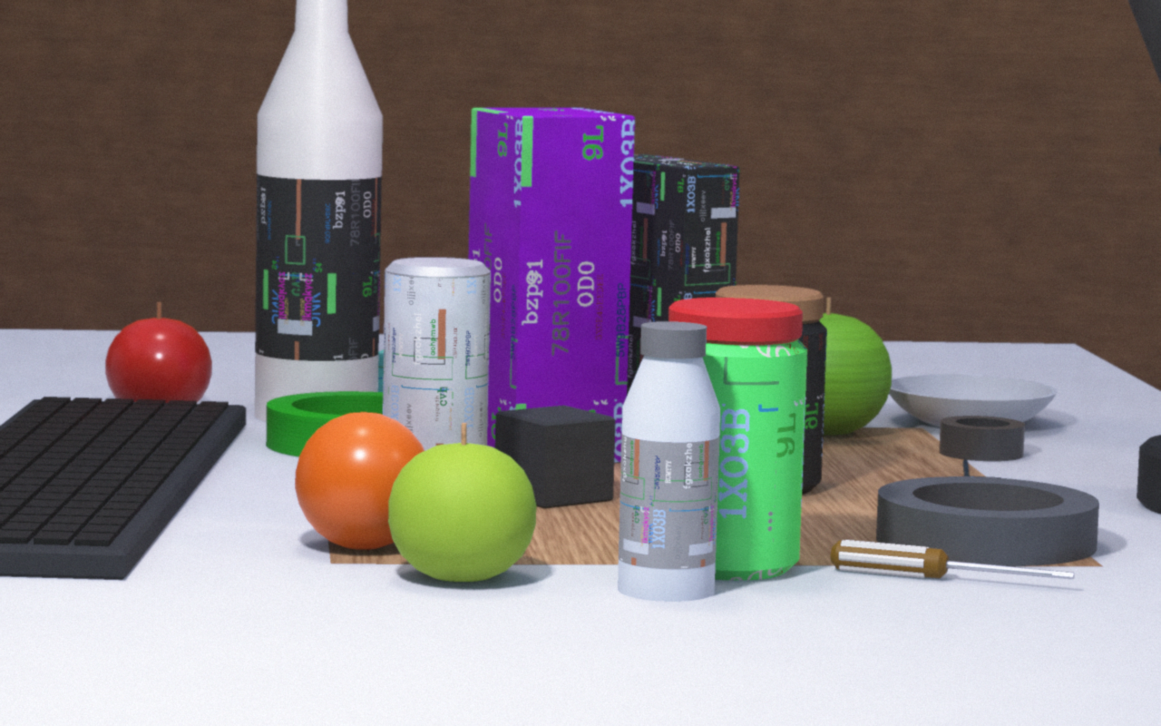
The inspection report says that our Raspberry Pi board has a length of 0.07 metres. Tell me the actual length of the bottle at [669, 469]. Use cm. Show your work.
Depth ≈ 136.5 cm
Endpoints: (665, 601), (674, 322)
Size in the image = √((674 − 665)² + (601 − 322)²) = 279 px
Focal length ≈ 3000 px
Actual size = depth × size in the image ÷ focal length = 136.5 × 279 ÷ 3000 = 12.7 cm
